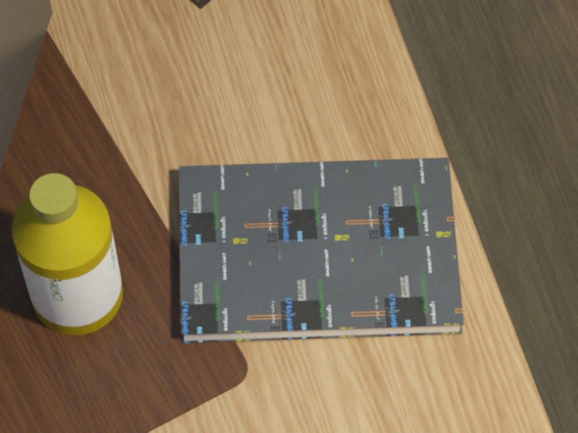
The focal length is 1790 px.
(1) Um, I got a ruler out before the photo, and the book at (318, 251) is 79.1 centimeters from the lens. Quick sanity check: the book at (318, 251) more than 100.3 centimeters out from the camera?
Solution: No.
